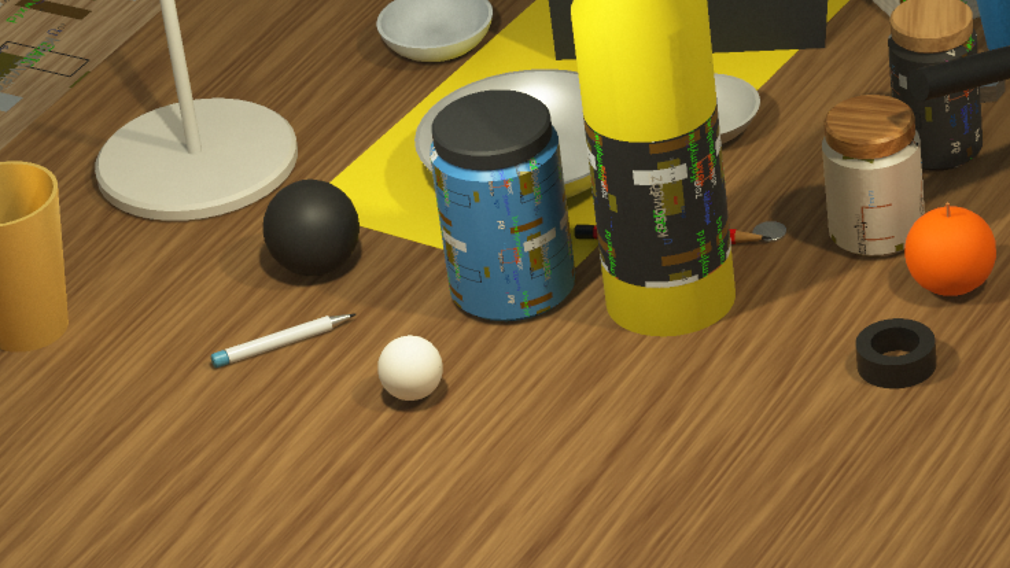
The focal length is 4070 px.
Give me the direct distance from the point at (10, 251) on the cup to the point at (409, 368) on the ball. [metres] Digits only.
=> 0.29
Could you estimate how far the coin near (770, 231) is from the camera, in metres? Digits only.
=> 2.8
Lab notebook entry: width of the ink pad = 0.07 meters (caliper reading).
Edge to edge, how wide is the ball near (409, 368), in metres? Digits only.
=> 0.04
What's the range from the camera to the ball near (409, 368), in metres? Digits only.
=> 2.65
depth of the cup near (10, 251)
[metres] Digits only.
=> 2.72
